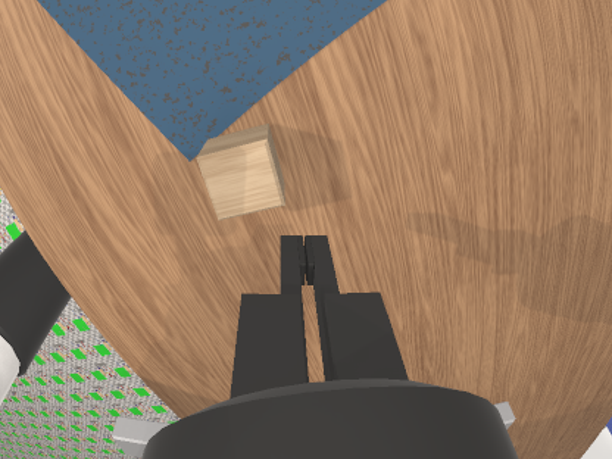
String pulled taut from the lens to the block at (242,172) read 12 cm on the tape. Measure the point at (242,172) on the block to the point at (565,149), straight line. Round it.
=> ~16 cm.
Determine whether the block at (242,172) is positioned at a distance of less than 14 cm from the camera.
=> Yes.
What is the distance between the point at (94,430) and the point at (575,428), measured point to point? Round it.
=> ~191 cm.
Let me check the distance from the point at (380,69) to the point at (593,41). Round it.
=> ~12 cm.
